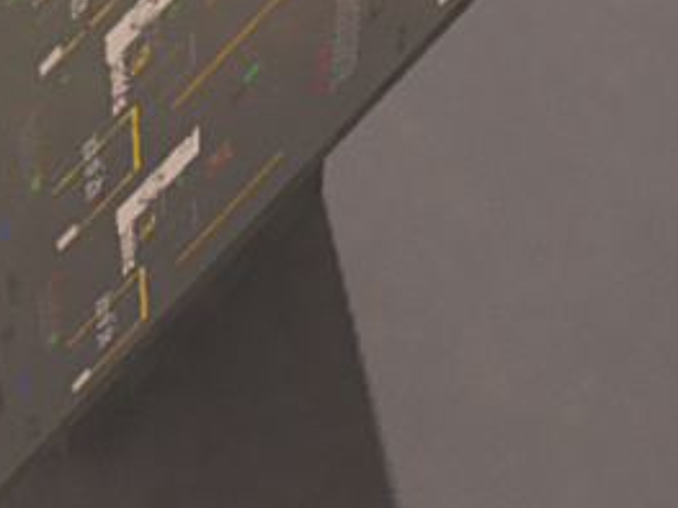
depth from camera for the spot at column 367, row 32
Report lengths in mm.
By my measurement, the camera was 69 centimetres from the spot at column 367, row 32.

690 mm.

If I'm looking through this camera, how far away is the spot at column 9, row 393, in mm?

Approx. 670 mm.

